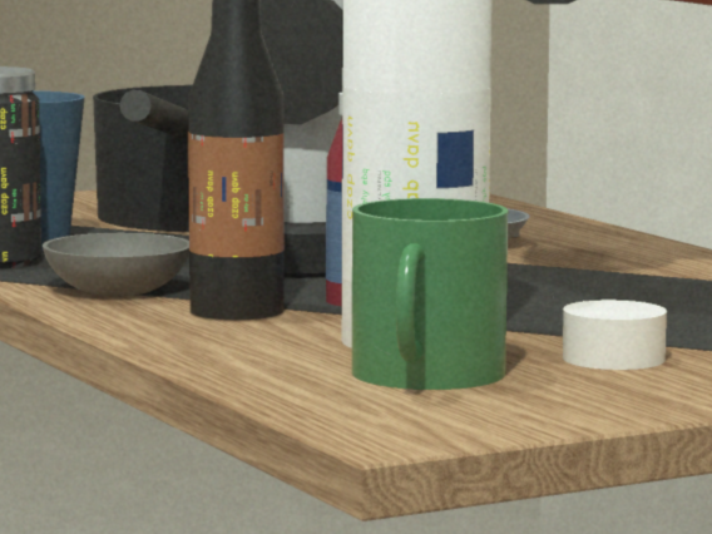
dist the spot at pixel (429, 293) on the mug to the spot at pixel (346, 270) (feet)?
approximately 0.4 feet
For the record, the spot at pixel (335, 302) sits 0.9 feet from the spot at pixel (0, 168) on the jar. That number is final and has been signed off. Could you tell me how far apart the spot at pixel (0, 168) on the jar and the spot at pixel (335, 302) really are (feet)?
0.9 feet
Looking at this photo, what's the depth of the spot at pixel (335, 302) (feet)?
approximately 5.7 feet
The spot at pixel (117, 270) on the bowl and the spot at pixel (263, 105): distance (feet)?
approximately 0.5 feet
